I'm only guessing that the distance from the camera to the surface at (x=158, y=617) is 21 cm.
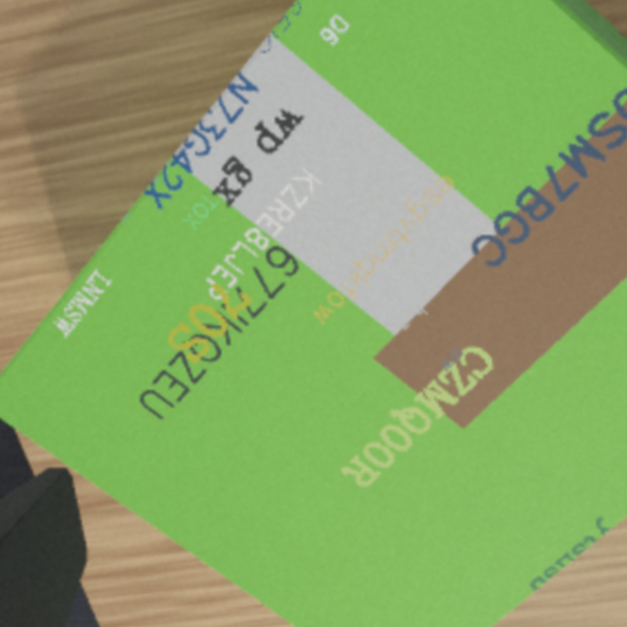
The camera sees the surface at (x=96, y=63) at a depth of 21 cm.
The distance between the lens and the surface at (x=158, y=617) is 28 cm.
